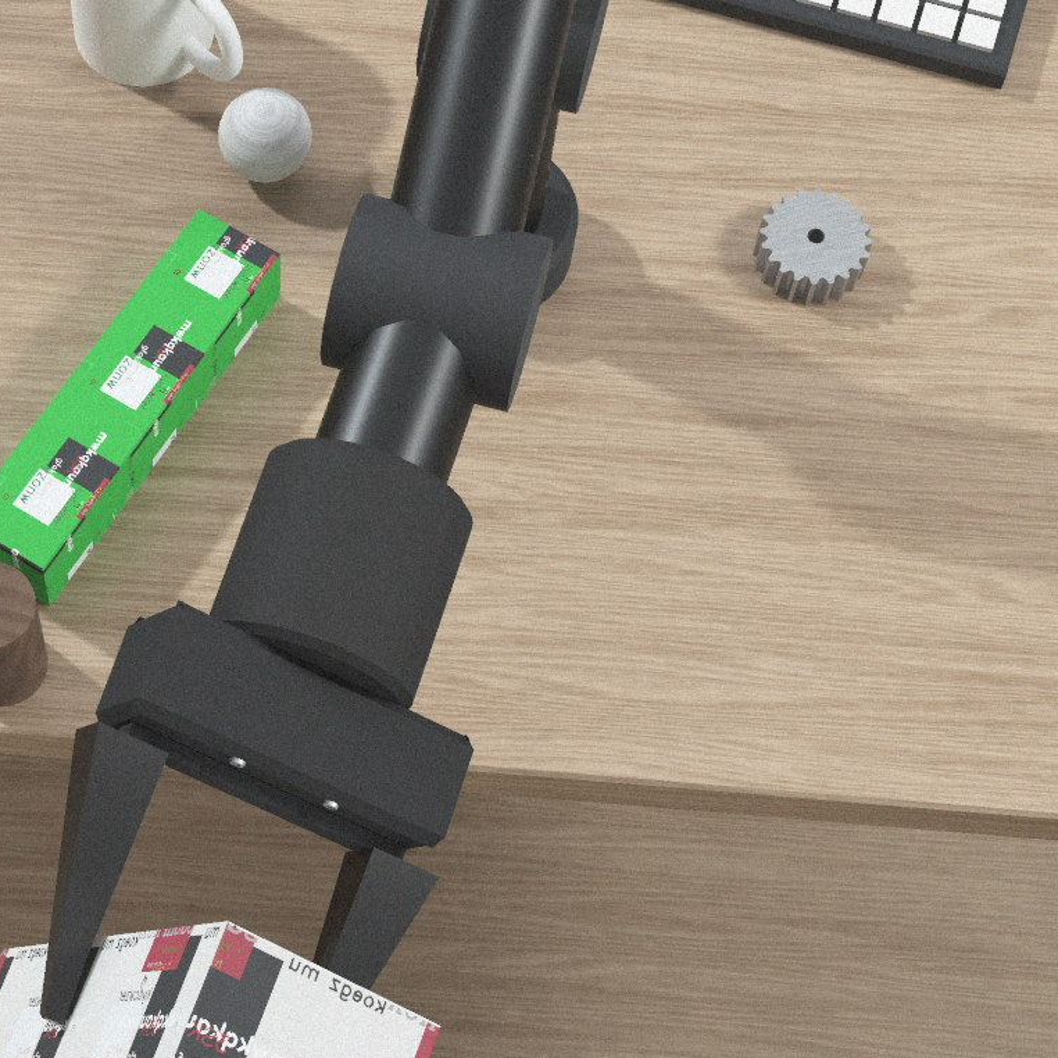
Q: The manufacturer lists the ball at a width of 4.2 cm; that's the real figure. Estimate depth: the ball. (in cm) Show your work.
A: True size = 4.2 cm (as stated)
Edges: (218, 134), (311, 134)
Size in the image = 311 - 218 = 93 px
Focal length ~ 2690 px
Depth = focal length * true size / size in the image = 2690 * 4.2 / 93 = 121.5 cm
